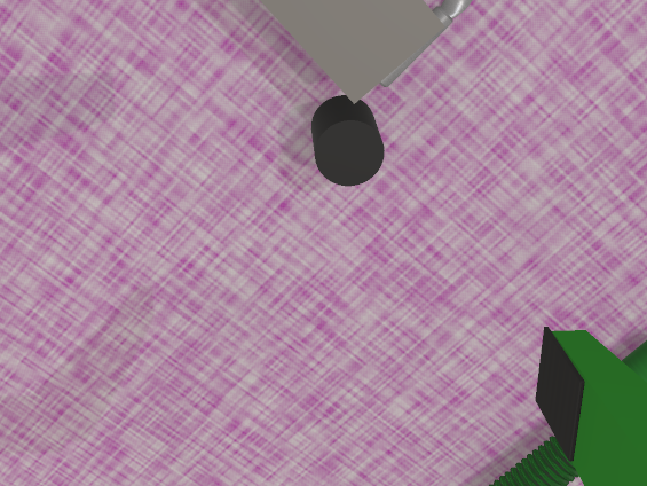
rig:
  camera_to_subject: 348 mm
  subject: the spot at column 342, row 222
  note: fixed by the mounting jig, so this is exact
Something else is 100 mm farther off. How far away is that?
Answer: 448 mm
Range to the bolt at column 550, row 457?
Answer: 380 mm
